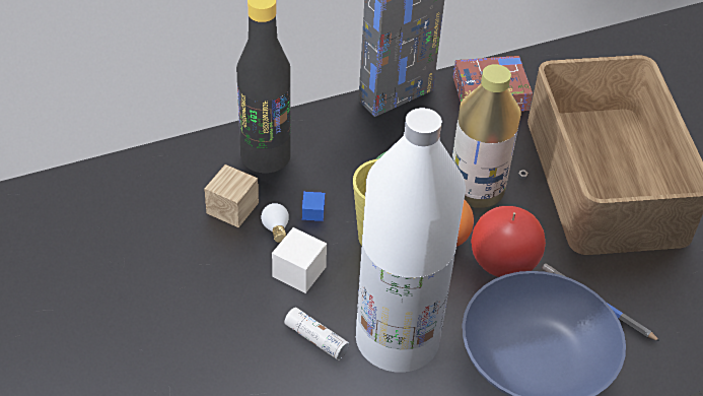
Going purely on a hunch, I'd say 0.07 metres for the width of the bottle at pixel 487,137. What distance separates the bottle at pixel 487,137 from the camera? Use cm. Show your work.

Real size ≈ 6.4 cm
Endpoints: (456, 131), (514, 140)
Size in pixels = √((514 - 456)² + (140 - 131)²) = 59 px
Focal length ≈ 1130 px
Distance from the camera = focal length · real size / size in pixels = 1130 · 6.4 / 59 = 122.6 cm
